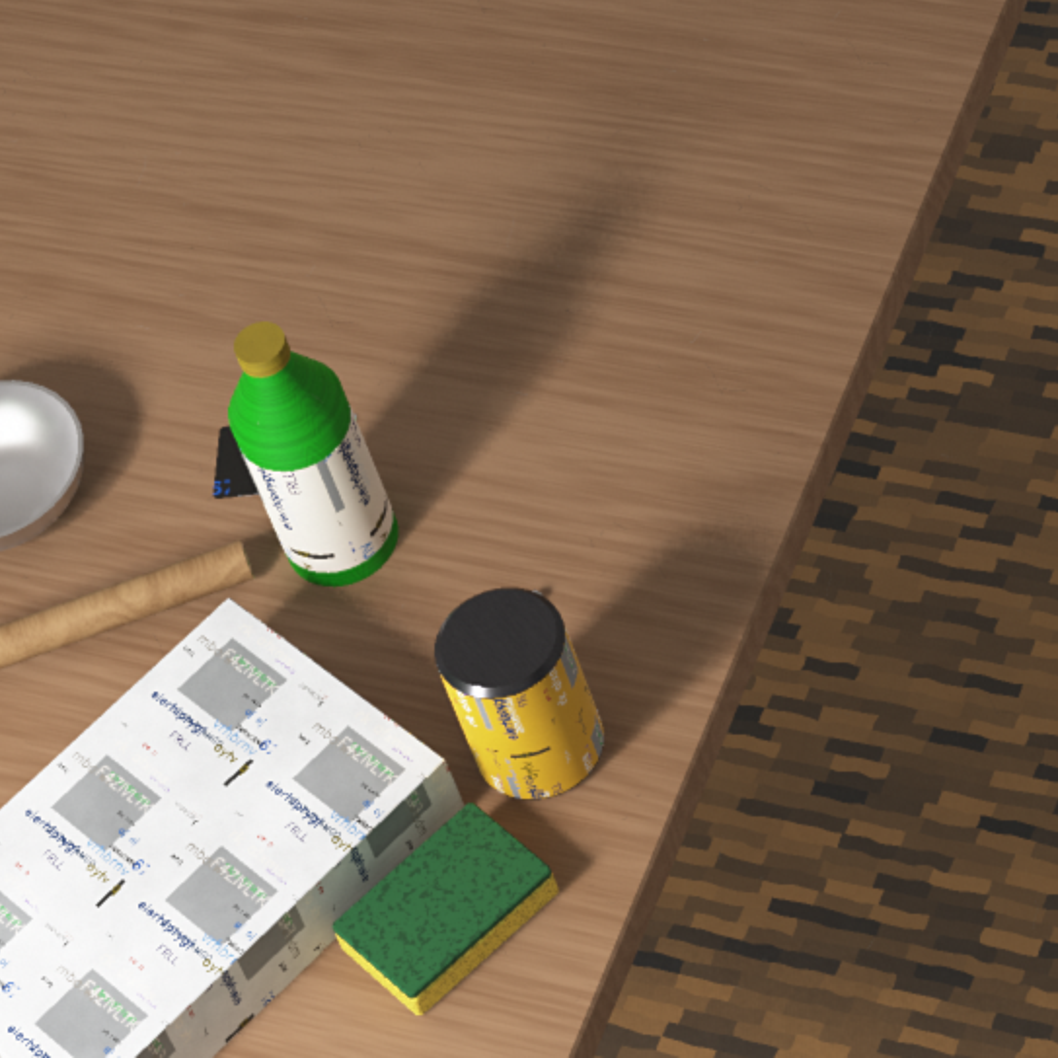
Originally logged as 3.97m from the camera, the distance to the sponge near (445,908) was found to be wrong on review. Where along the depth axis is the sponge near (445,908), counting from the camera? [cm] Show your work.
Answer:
Real span ≈ 7.2 cm
Edges: (404, 861), (487, 954)
Apparent span = sqrt((487 - 404)^2 + (954 - 861)^2) = 125 px
Focal length ≈ 5230 px
Distance = focal length * real span / apparent span = 5230 * 7.2 / 125 = 301.2 cm
